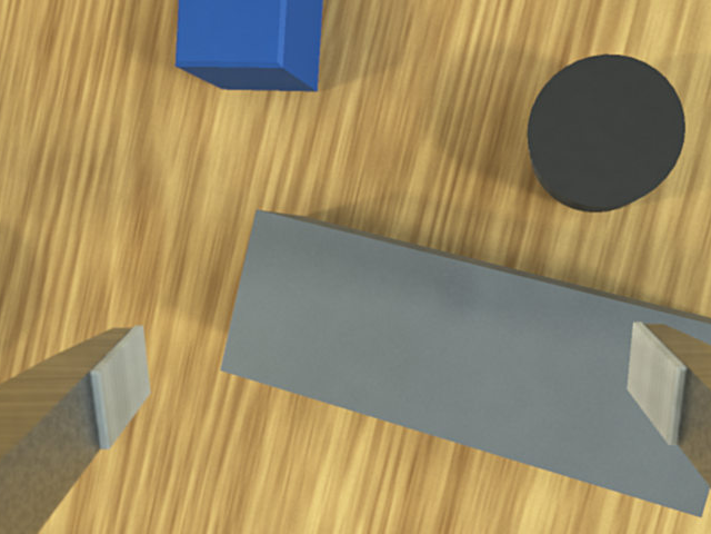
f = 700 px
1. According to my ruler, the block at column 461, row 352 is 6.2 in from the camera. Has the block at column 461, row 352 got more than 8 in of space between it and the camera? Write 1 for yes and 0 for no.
0
